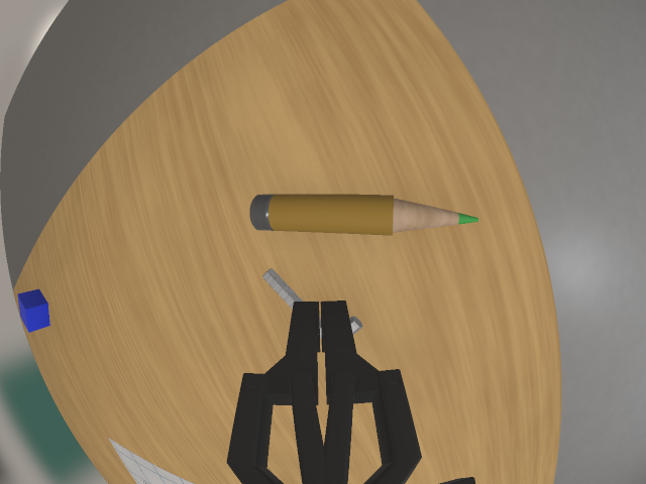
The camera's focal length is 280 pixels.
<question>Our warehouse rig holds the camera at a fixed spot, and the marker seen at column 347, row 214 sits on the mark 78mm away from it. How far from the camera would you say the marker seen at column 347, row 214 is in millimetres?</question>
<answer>78mm</answer>
